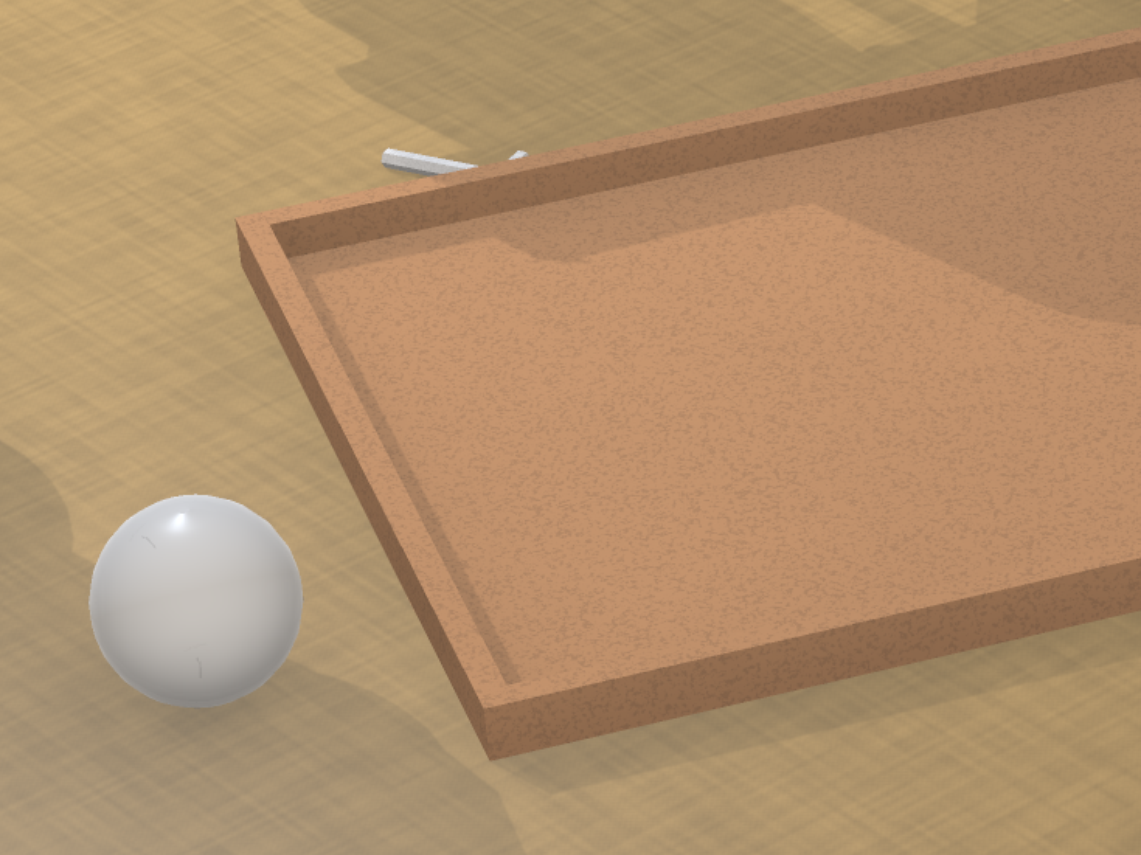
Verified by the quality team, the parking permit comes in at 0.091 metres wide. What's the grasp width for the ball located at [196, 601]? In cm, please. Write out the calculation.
Distance from the camera ≈ 135.6 cm
Opposite edges: (89, 601), (301, 601)
Size in pixels = 301 - 89 = 212 px
Focal length ≈ 6790 px
Physical size = distance from the camera * size in pixels / focal length = 135.6 * 212 / 6790 = 4.2 cm
